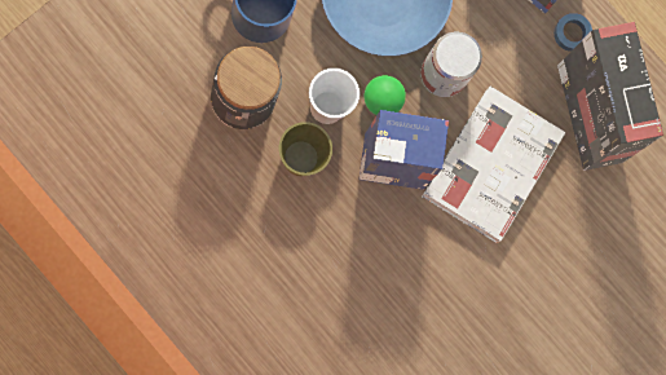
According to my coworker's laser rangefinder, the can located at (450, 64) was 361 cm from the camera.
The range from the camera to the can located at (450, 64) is 361 cm.
